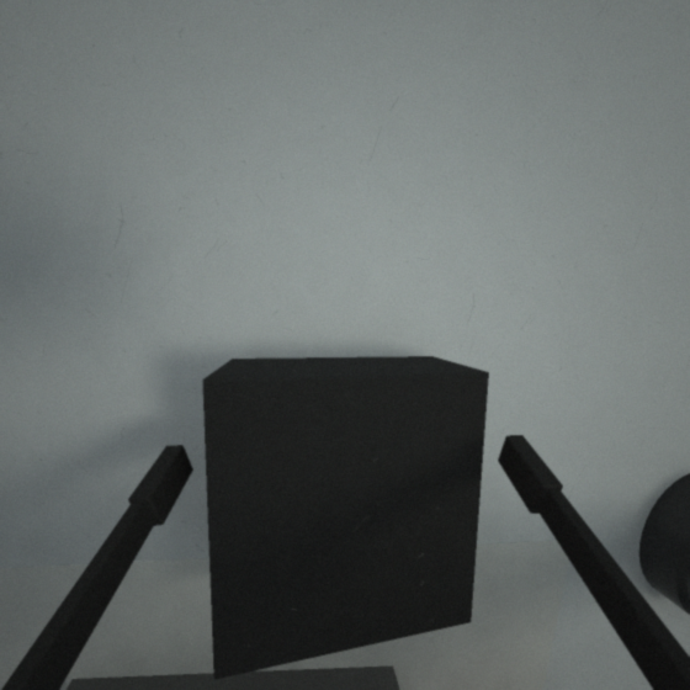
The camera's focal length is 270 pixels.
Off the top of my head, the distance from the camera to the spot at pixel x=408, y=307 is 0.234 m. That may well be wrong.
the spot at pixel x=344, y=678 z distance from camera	0.137 m
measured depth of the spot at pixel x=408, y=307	0.127 m
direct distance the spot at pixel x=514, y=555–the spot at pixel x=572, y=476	0.056 m
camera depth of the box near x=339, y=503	0.087 m
